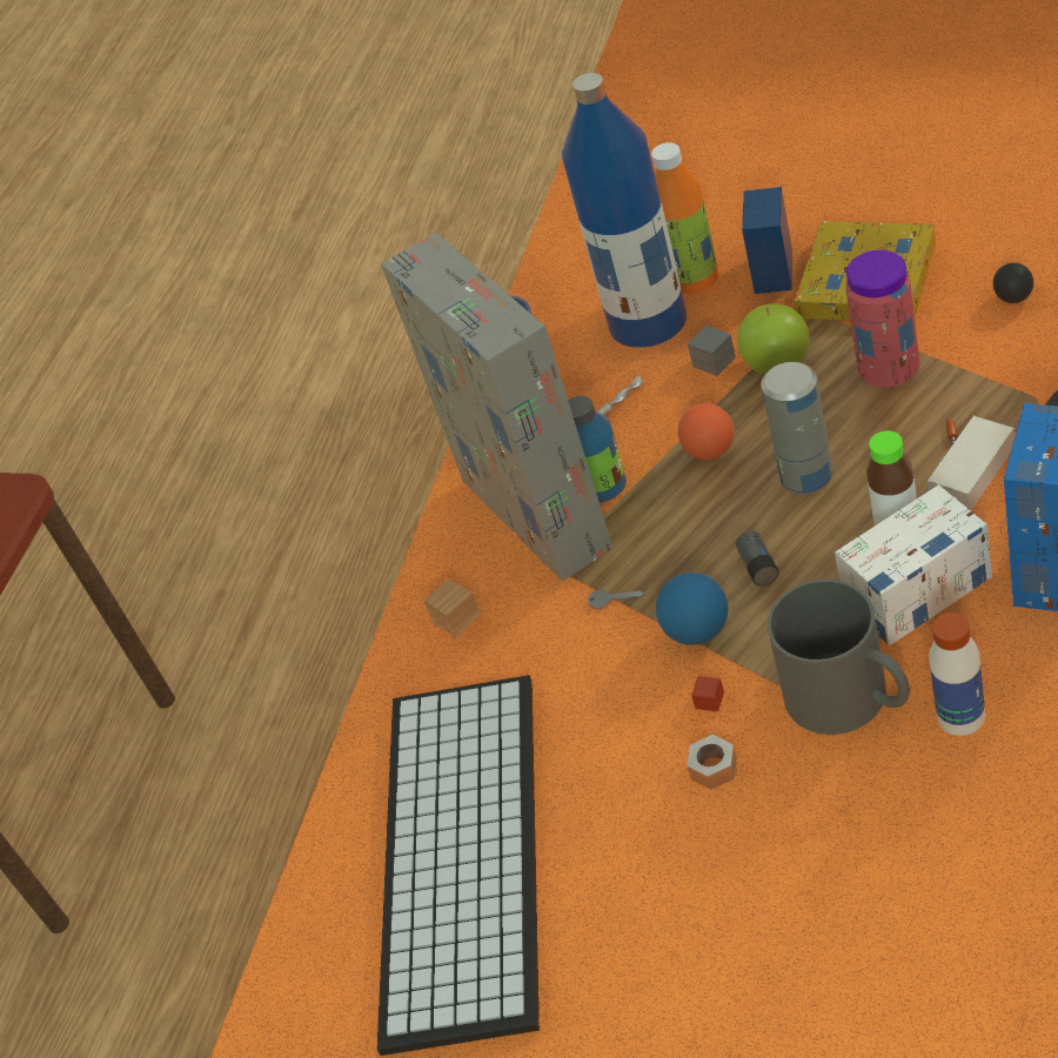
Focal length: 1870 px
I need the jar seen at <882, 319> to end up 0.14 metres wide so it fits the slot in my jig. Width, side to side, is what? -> 0.06 metres
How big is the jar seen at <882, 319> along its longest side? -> 0.14 metres
